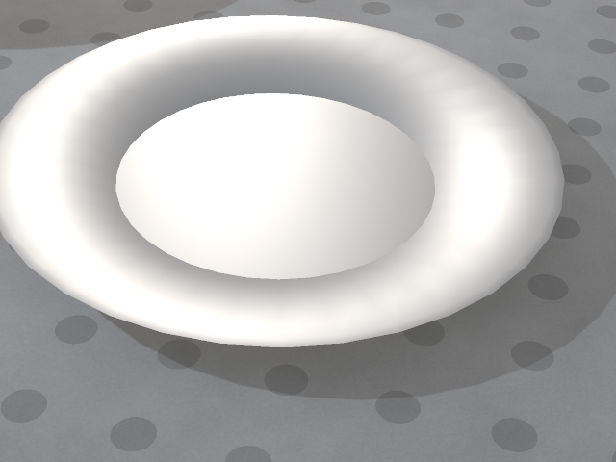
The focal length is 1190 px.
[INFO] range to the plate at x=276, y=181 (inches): 15.3
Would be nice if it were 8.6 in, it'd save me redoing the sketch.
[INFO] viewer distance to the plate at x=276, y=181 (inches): 15.3
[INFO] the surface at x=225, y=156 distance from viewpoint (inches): 15.7
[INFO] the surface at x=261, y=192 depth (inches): 15.1
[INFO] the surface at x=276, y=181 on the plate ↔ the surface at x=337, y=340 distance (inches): 3.5
